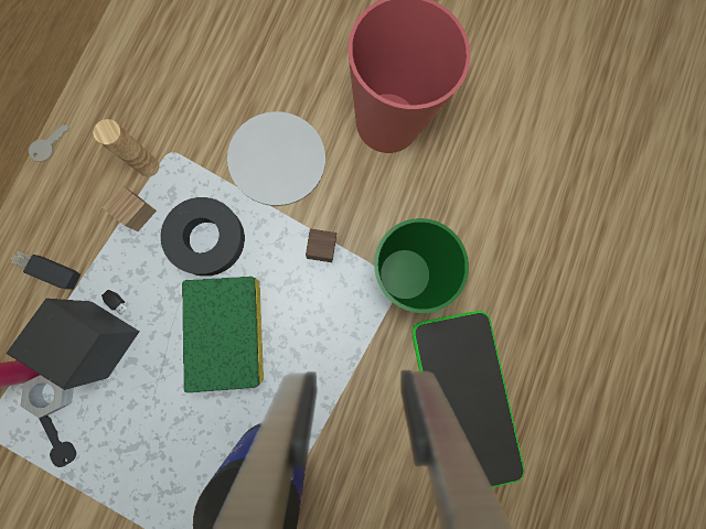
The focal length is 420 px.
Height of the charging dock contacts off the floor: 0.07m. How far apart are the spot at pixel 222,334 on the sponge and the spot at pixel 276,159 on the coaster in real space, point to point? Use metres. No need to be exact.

0.17

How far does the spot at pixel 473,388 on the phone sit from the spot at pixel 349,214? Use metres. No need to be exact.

0.2

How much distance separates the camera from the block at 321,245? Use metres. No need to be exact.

0.37

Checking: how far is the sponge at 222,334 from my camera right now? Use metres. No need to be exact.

0.35

